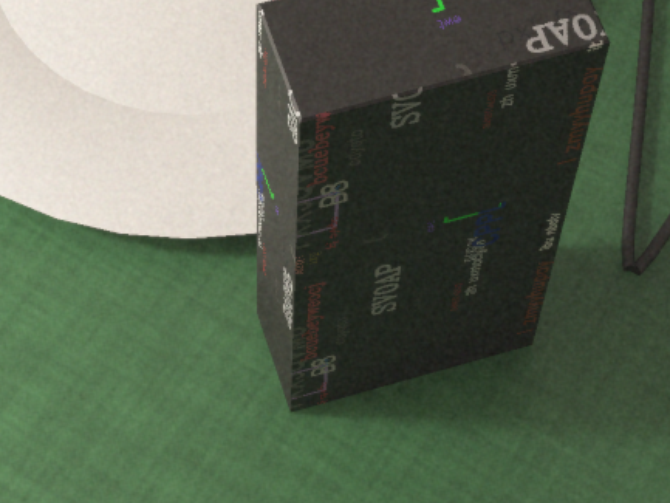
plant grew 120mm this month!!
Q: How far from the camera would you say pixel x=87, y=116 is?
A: roughly 776mm
